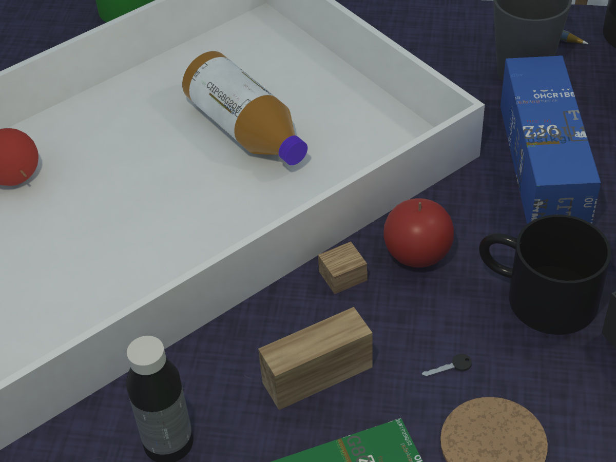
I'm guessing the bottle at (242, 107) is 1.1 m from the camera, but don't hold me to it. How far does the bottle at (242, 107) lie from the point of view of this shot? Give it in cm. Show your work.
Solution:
Physical size: about 6.4 cm
Edge pixels: (228, 133), (265, 89)
Apparent size = sqrt((265 - 228)^2 + (133 - 89)^2) = 57 px
Focal length: about 1080 px
Depth = focal length * physical size / apparent size = 1080 * 6.4 / 57 = 121.3 cm
